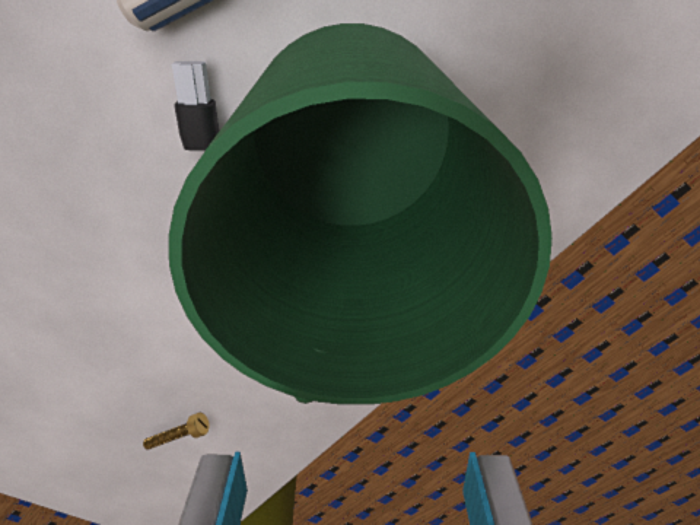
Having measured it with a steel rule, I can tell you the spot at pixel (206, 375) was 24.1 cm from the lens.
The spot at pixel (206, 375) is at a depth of 24.1 cm.
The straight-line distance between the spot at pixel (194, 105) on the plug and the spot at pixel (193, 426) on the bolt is 17.2 cm.
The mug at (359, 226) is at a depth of 18.9 cm.
